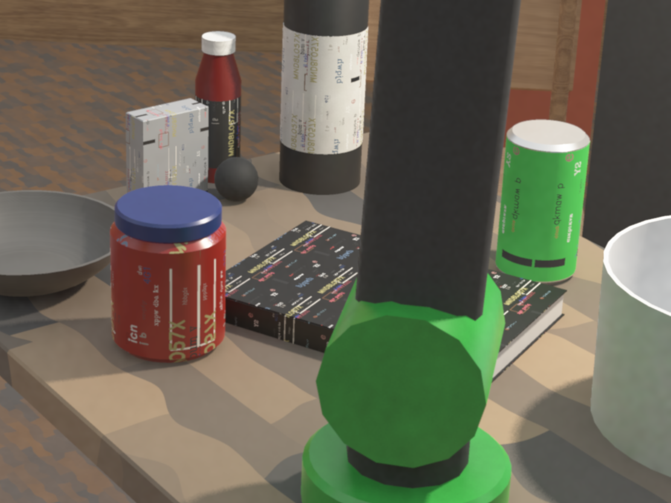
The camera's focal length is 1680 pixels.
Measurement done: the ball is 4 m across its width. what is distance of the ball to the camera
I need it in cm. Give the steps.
4 m can't be right, so I'll go by the picture.
Physical size ≈ 3.9 cm
Edge pixels: (214, 179), (258, 179)
Apparent size = 258 - 214 = 44 px
Depth = focal length * physical size / apparent size = 1680 * 3.9 / 44 = 148.9 cm
